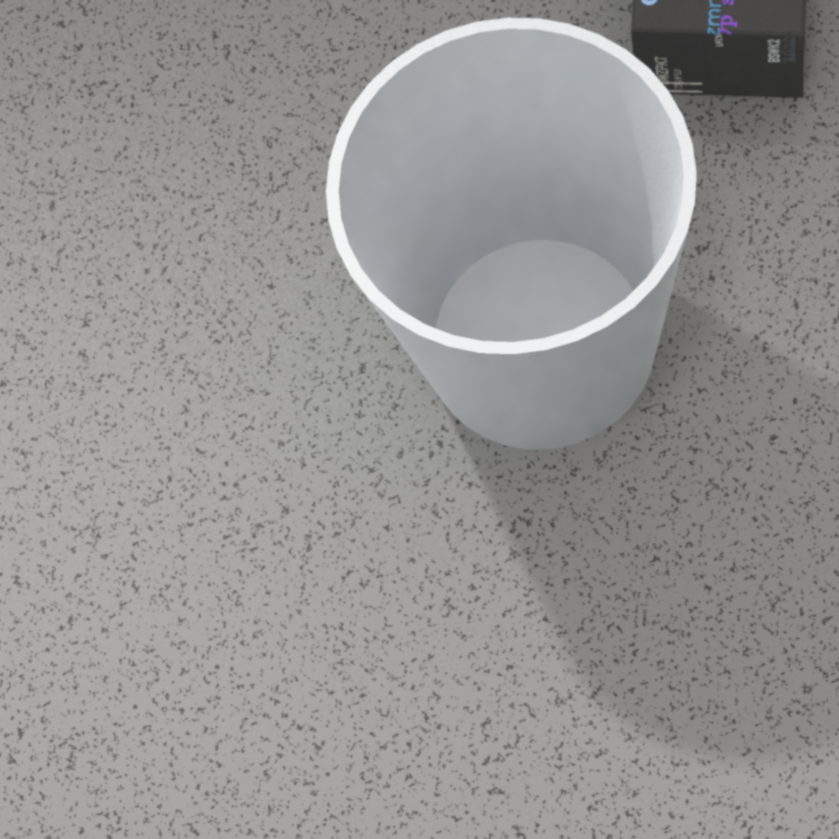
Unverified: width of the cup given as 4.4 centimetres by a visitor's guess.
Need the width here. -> 8.9 centimetres
